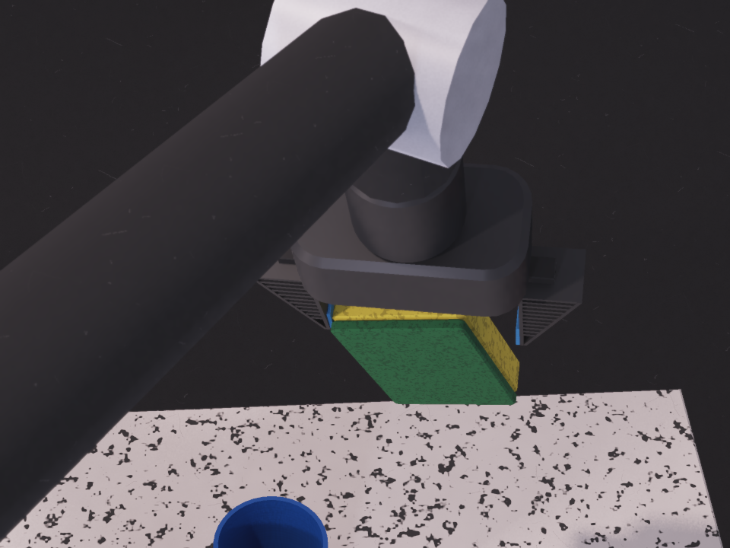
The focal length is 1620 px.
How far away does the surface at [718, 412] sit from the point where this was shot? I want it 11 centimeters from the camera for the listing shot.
234.2 centimeters
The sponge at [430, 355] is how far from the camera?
80.9 centimeters
